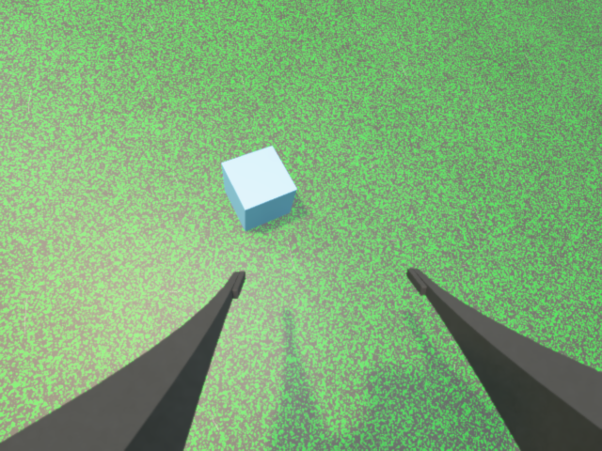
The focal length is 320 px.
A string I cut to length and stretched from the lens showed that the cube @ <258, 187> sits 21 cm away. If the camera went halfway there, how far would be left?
Going by the figure you gave, it's 10.5 cm.
